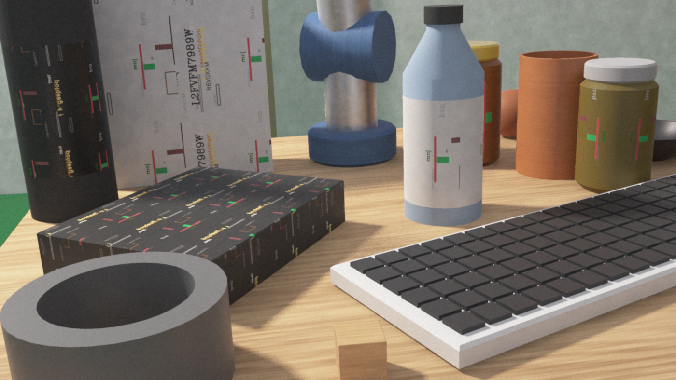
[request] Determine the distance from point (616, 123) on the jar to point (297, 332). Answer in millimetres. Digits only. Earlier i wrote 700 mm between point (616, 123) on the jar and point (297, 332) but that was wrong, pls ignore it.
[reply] 350
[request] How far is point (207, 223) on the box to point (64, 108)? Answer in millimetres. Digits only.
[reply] 190
